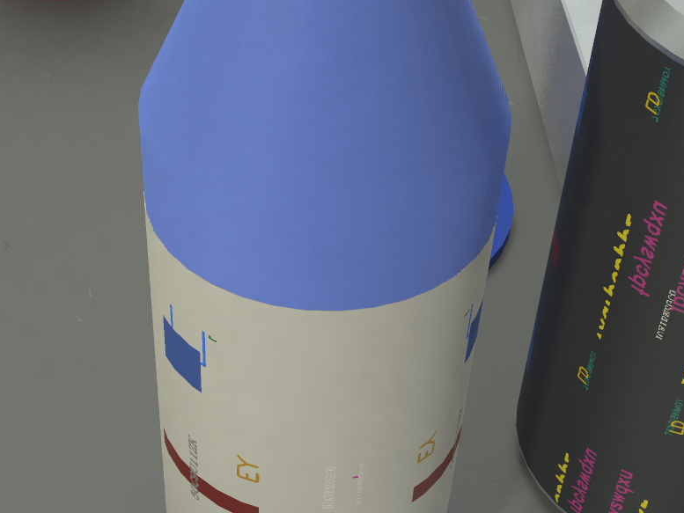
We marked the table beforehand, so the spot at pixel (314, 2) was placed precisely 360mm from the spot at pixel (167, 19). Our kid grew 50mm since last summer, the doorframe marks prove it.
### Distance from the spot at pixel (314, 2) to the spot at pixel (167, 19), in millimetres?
360mm

